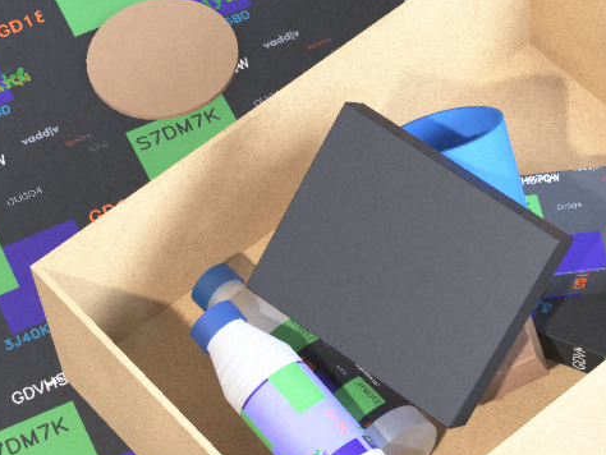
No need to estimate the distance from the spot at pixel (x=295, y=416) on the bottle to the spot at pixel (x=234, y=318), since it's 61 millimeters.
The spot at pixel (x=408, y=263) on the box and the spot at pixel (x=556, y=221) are 122 millimeters apart.
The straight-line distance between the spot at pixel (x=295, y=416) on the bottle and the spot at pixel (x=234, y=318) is 61 millimeters.
